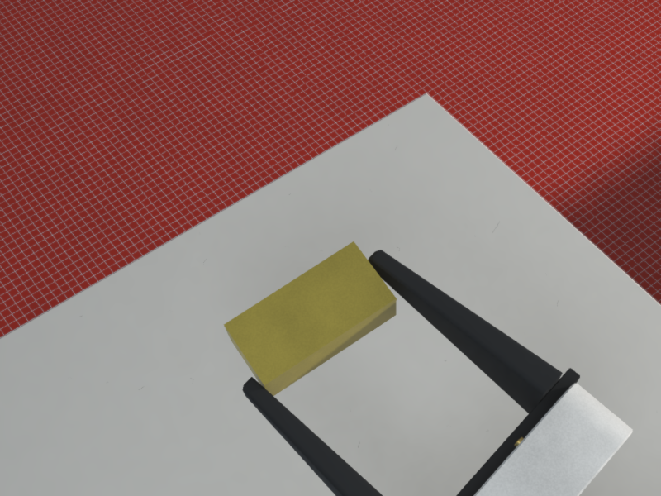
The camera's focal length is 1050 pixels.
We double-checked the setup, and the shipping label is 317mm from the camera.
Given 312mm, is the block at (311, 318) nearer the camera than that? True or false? false
